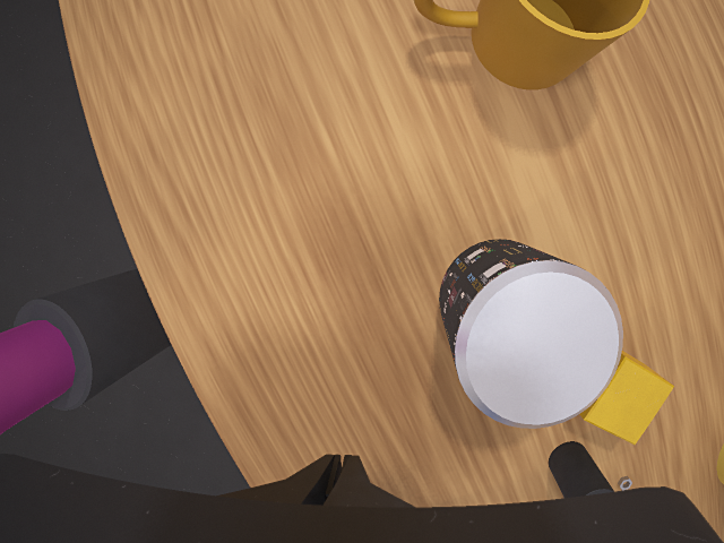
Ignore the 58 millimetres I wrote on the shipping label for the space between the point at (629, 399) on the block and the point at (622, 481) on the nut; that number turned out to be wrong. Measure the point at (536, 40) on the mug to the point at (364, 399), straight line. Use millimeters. around 237 millimetres
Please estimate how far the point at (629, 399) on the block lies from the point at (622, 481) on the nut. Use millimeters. around 103 millimetres
